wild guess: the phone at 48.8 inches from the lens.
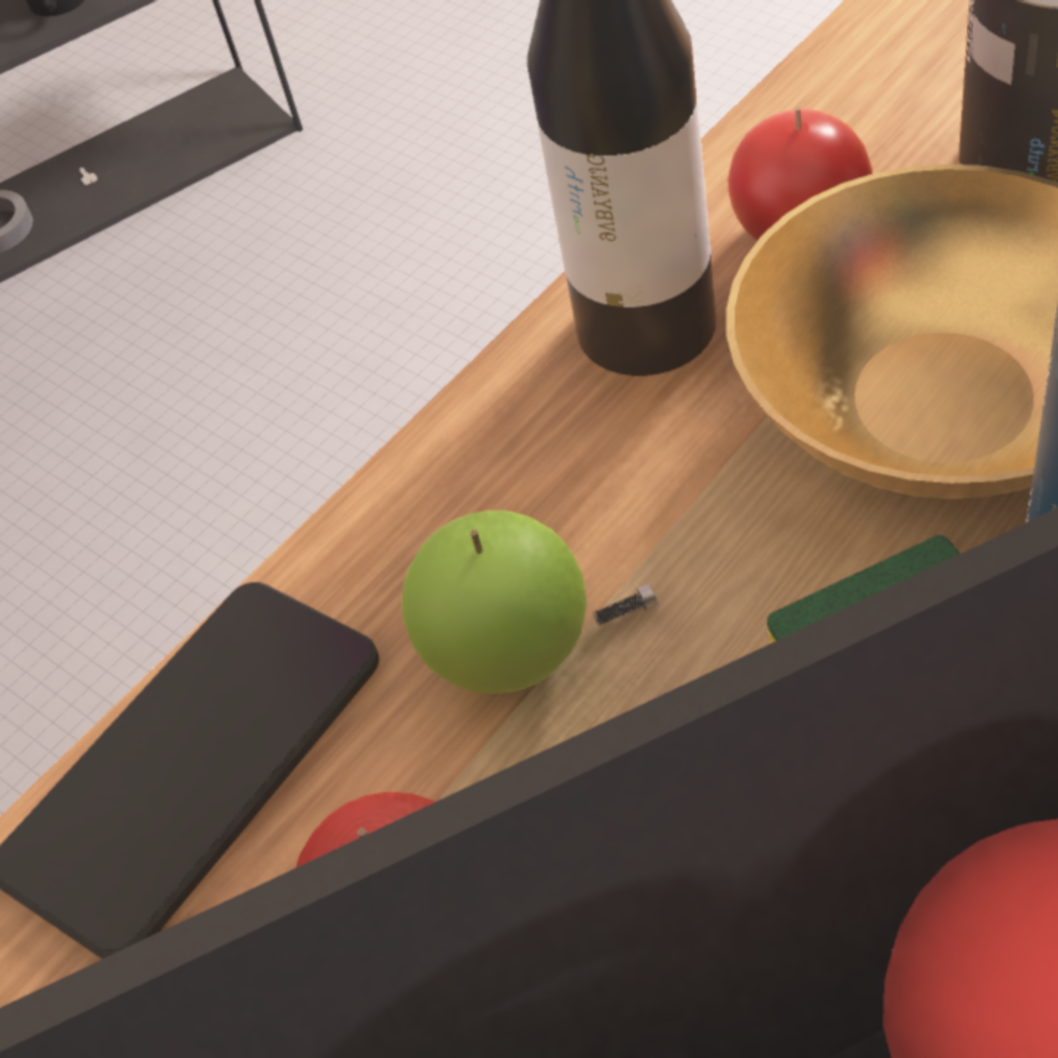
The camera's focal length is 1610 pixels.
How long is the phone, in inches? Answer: I'd put the phone at 5.6 inches.
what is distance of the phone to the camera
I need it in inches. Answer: About 22.2 inches.
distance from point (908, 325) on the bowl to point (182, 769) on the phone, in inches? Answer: The distance is about 13.2 inches.
